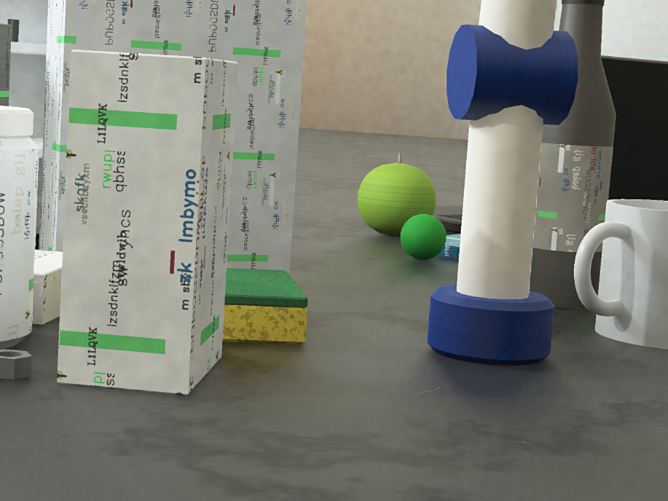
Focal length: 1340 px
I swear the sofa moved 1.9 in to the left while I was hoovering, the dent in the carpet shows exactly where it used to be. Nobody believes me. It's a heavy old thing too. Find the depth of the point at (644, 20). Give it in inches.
162 in
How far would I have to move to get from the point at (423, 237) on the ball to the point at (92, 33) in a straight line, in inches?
15 in
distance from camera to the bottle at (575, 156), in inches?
37 in
